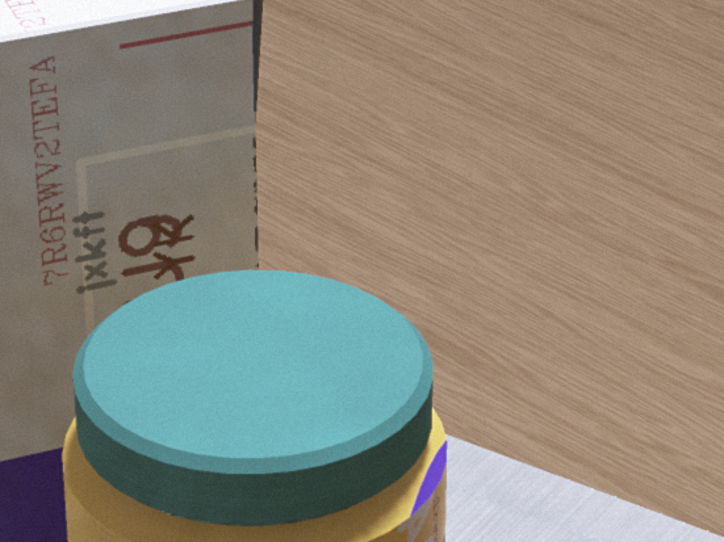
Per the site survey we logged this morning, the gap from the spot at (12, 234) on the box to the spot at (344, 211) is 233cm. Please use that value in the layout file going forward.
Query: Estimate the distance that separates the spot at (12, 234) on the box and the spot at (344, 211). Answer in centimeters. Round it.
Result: 233cm.
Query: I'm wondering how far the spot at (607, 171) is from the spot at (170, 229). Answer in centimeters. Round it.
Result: 240cm.
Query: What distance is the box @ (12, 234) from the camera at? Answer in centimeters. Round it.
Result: 45cm.
